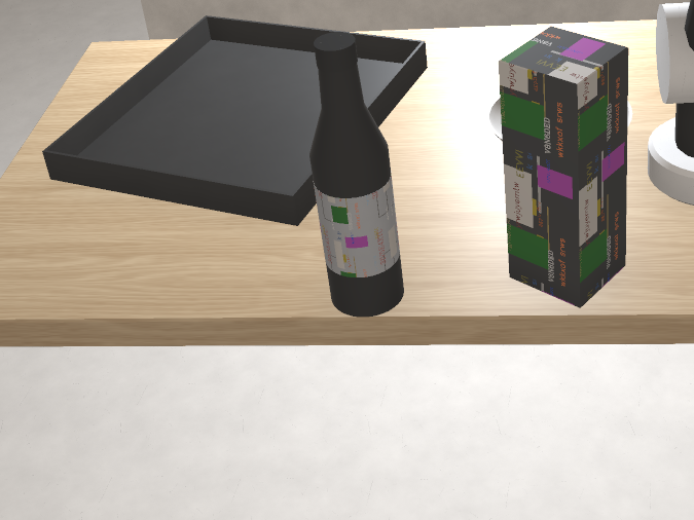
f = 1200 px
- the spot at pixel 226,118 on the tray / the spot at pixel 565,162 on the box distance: 18.6 inches.
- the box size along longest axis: 8.4 inches.
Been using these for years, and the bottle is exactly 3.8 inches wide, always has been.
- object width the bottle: 3.8 inches.
